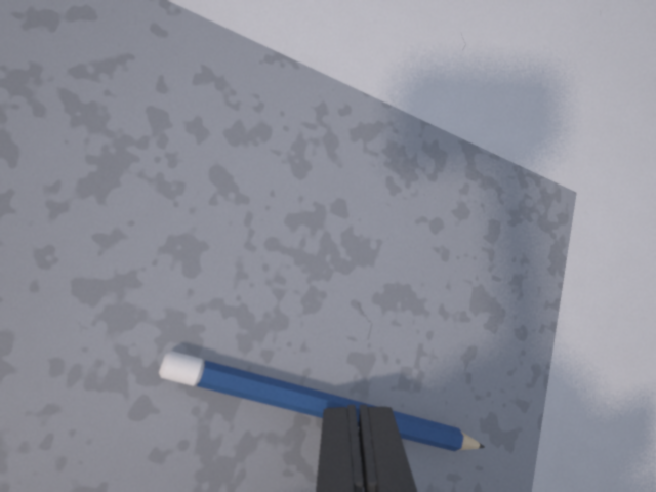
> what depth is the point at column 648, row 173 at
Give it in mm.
about 202 mm
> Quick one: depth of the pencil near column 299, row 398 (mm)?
about 129 mm
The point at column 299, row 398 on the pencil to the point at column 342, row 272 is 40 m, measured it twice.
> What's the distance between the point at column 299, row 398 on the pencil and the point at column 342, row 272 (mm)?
That 40 m doesn't fit this picture. I'd estimate 40 mm.
